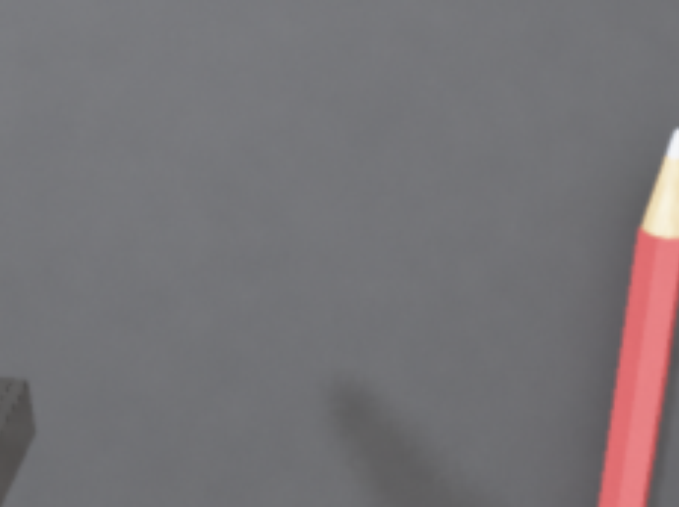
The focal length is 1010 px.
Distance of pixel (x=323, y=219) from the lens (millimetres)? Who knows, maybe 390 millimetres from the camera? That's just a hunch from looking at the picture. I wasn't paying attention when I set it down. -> Approximately 223 millimetres
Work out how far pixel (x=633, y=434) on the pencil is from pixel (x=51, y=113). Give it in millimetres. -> Approximately 146 millimetres
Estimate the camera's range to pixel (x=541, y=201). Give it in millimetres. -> Approximately 221 millimetres
